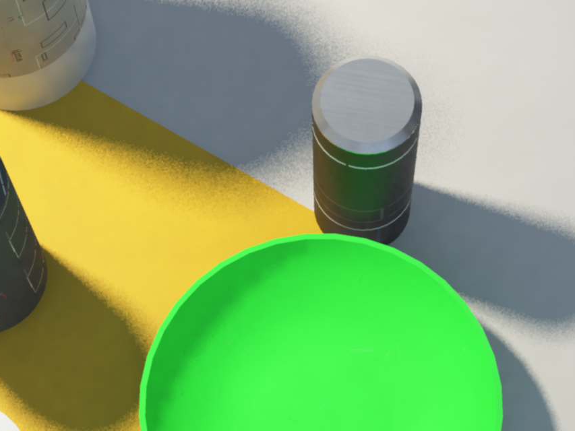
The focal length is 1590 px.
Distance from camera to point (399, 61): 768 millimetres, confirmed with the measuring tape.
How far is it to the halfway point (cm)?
38.4 cm
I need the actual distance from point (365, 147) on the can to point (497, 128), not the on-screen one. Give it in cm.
roughly 14.4 cm
